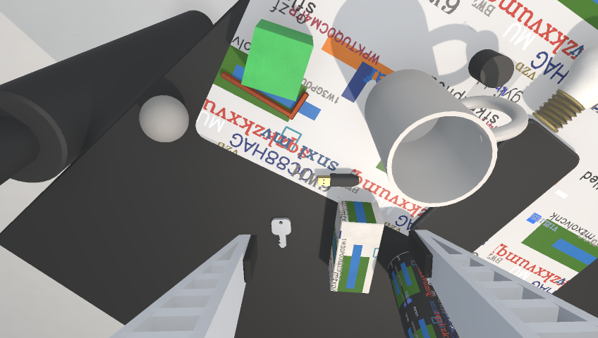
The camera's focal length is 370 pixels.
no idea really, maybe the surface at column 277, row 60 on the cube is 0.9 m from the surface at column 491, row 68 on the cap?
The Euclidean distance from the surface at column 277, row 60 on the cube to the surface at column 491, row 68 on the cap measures 0.17 m.
